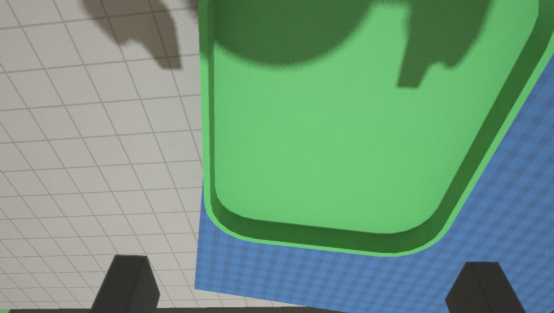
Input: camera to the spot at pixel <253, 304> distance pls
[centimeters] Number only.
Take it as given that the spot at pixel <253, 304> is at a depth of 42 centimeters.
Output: 42
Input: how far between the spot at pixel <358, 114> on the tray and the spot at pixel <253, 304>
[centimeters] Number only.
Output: 26.8
